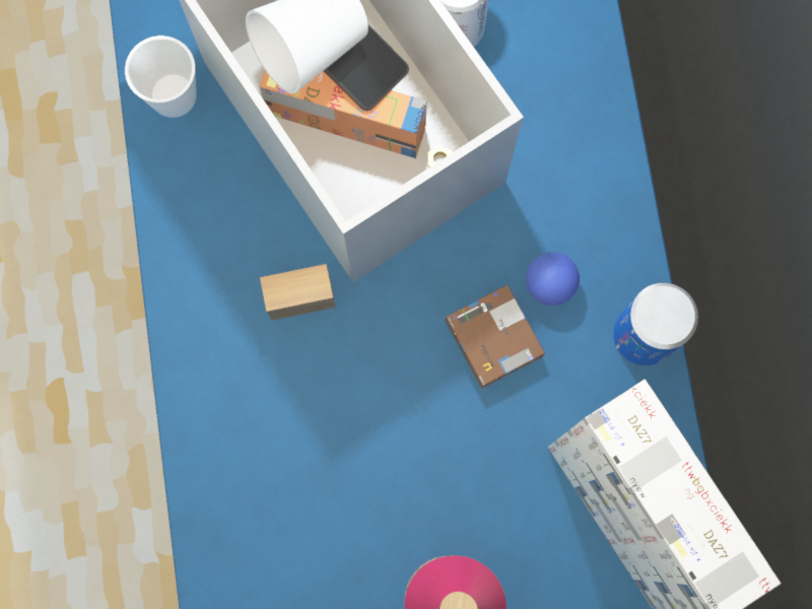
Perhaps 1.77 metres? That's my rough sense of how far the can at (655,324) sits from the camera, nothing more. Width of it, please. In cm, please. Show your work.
Distance ~ 130.5 cm
Endpoints: (632, 301), (678, 347)
Size in pixels = sqrt((678 - 632)**2 + (347 - 301)**2) = 65 px
Focal length ~ 1330 px
Actual size = distance * size in pixels / focal length = 130.5 * 65 / 1330 = 6.4 cm
